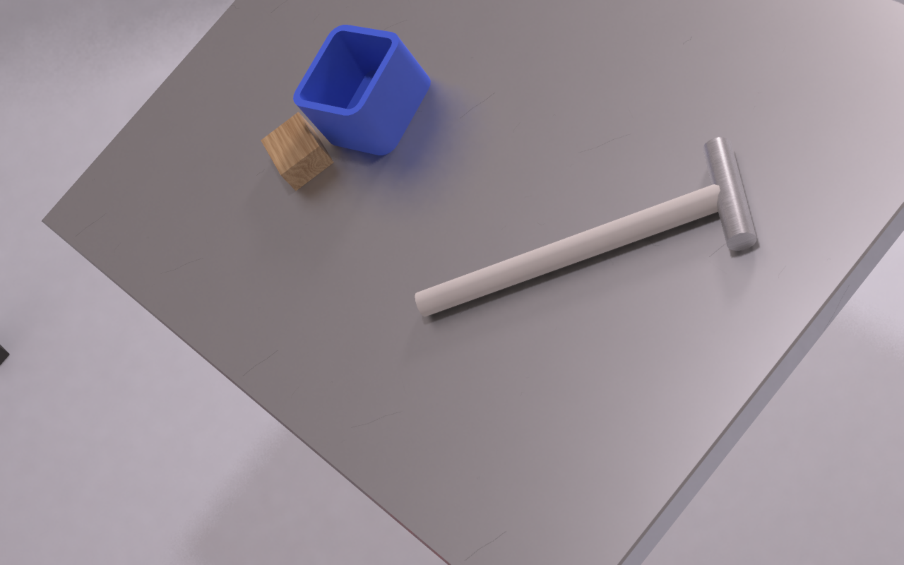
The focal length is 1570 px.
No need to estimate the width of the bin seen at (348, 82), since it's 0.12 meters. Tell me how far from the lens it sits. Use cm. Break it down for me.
True size = 12.0 cm (given)
Edge pixels: (313, 60), (412, 117)
Size in the image = √((412 - 313)² + (117 - 60)²) = 114 px
Distance from the camera = focal length × true size / size in the image = 1570 × 12.0 / 114 = 165.3 cm
